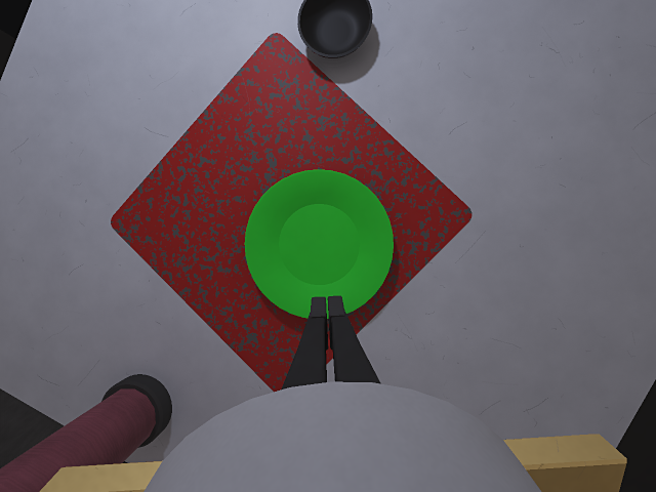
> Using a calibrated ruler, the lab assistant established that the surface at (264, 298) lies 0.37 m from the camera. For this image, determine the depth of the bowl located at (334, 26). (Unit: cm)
approx. 35.1 centimetres
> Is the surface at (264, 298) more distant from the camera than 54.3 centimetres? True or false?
false
